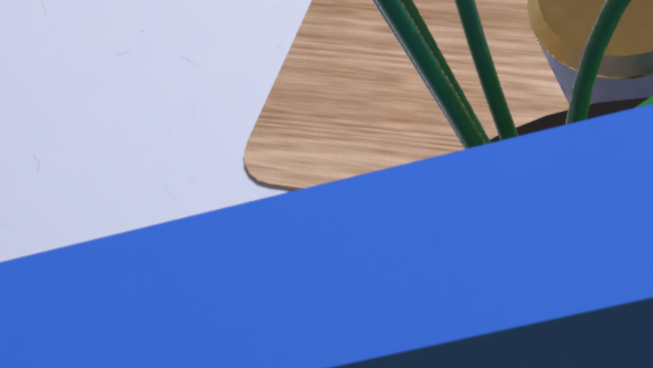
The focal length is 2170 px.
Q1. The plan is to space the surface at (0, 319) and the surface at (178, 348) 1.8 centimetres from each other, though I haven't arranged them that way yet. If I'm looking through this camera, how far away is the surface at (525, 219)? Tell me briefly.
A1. Approximately 19 centimetres.

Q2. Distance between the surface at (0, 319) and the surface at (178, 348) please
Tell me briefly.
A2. It comes to 2 centimetres.

